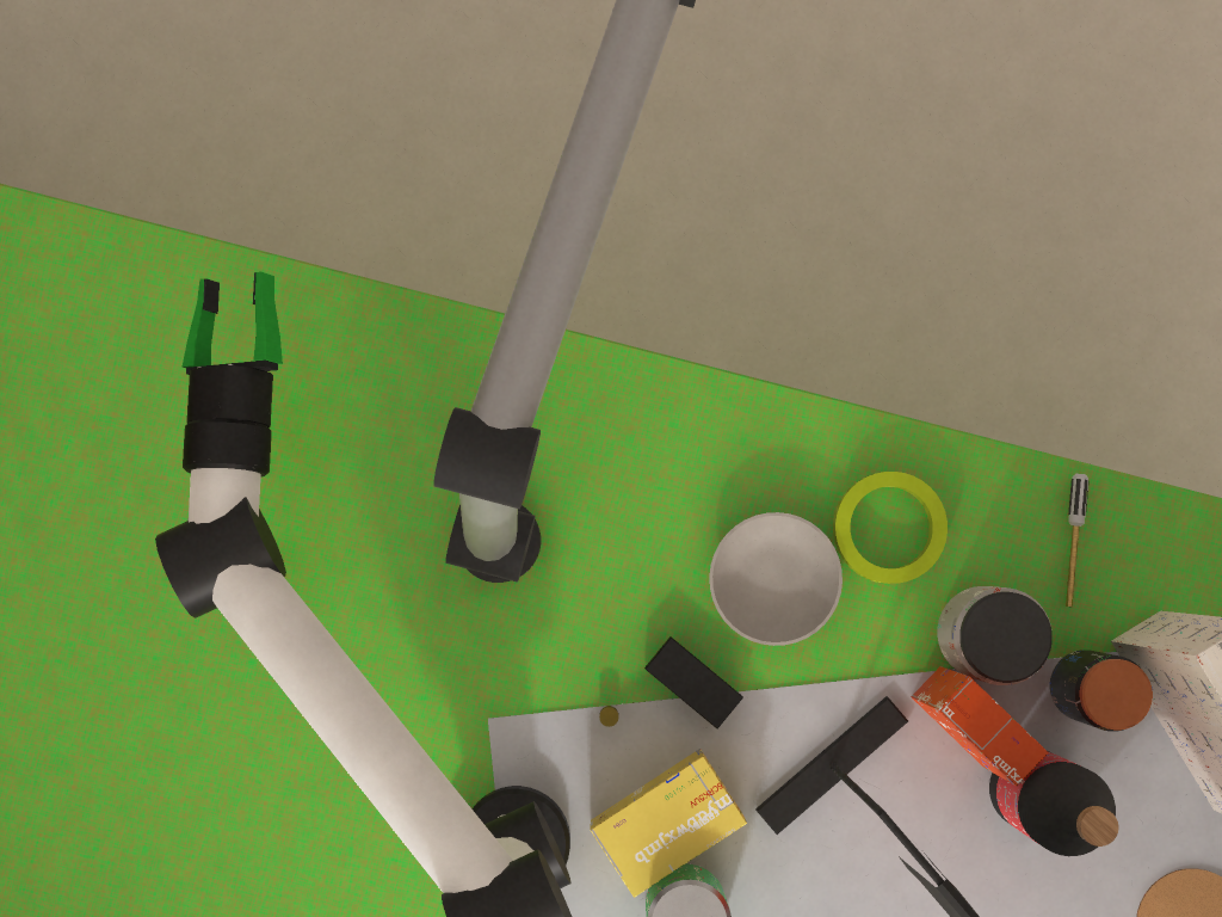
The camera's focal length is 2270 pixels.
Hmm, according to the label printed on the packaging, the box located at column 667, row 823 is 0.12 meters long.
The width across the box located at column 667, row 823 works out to 0.08 meters.
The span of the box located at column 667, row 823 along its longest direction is 0.12 meters.
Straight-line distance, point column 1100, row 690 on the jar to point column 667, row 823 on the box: 0.4 meters.
